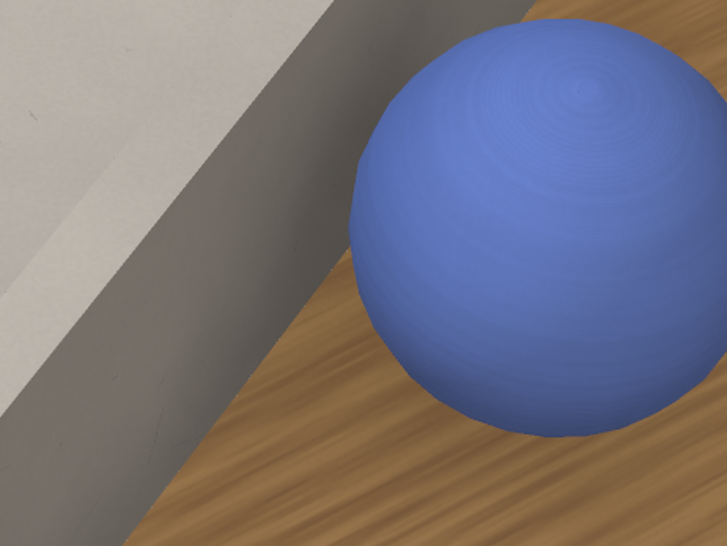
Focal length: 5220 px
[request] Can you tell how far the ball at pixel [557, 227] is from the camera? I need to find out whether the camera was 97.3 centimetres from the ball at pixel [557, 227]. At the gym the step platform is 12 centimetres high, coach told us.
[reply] 73.2 centimetres
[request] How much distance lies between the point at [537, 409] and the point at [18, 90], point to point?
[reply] 10.8 centimetres
